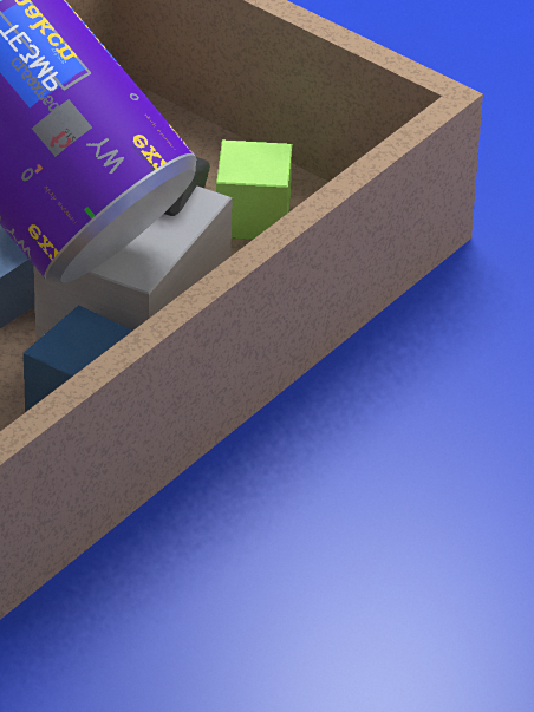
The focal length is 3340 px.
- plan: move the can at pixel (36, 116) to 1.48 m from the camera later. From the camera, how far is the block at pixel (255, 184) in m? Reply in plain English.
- 1.37 m, roughly.
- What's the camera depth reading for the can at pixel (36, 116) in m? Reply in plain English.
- 1.24 m from the camera.
